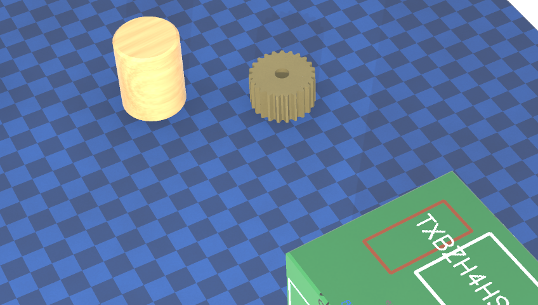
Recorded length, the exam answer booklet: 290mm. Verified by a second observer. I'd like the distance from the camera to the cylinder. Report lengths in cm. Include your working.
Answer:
Actual size ≈ 5.6 cm
Edge pixels: (142, 17), (159, 120)
Size in pixels = sqrt((159 - 142)^2 + (120 - 17)^2) = 104 px
Focal length ≈ 1320 px
Depth = focal length * actual size / size in pixels = 1320 * 5.6 / 104 = 71.1 cm
